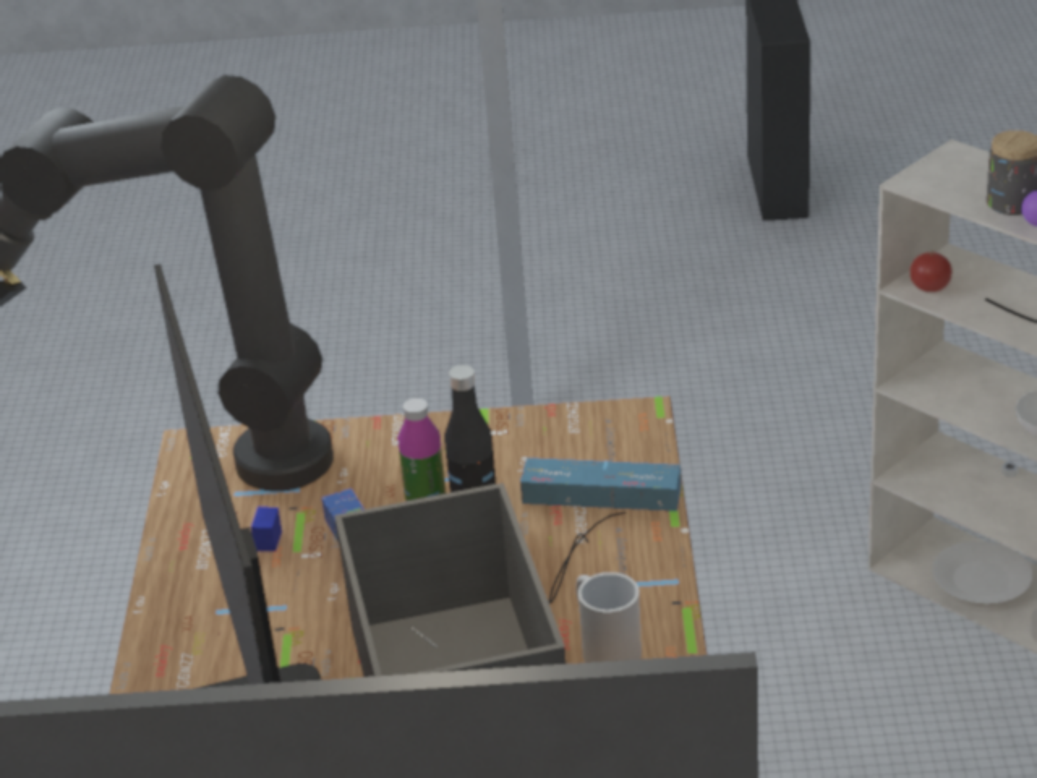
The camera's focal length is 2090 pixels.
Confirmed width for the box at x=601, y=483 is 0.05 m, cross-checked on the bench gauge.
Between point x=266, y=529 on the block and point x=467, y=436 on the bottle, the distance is 0.24 m.
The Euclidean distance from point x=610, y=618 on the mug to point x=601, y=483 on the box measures 0.27 m.
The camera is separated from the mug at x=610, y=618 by 1.97 m.
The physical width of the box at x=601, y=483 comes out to 0.05 m.
